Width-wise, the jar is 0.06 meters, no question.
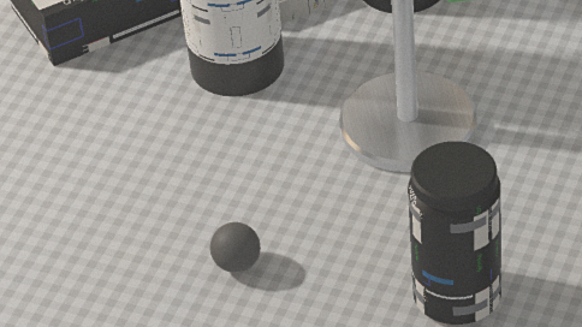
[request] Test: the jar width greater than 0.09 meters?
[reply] No
